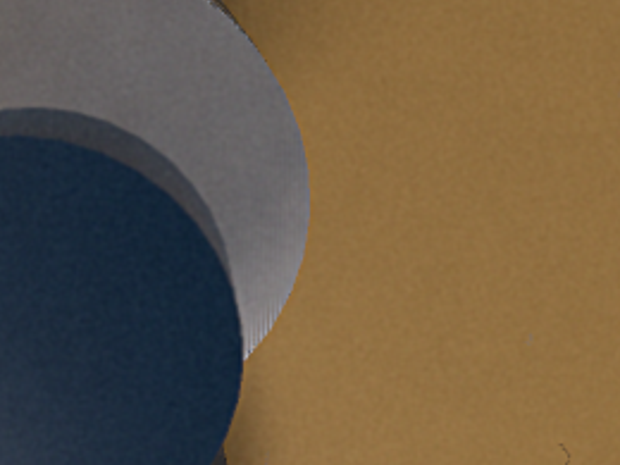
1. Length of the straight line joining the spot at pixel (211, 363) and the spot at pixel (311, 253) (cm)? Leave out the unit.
16.1
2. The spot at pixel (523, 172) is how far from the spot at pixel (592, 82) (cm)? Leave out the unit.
2
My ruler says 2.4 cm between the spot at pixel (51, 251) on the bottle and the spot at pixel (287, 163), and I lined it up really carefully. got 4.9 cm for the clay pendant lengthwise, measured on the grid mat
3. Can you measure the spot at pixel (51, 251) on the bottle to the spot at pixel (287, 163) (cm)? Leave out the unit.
2.4
